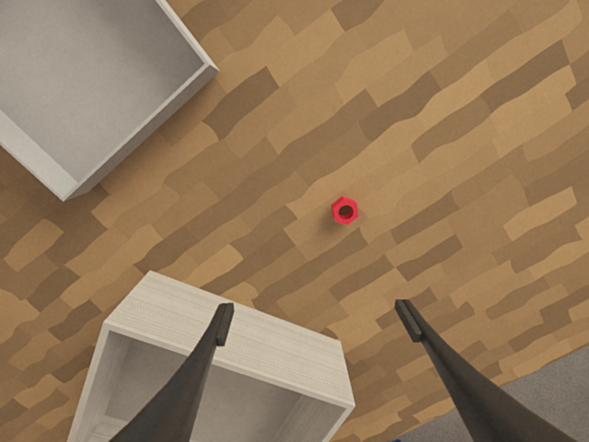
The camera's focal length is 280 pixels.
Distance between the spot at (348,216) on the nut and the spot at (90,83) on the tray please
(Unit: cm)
21 cm
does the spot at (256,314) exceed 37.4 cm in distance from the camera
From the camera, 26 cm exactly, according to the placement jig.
no
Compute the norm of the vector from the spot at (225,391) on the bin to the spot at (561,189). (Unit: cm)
36.2 cm
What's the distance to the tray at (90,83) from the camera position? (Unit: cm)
19.5 cm
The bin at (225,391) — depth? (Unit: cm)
29.7 cm
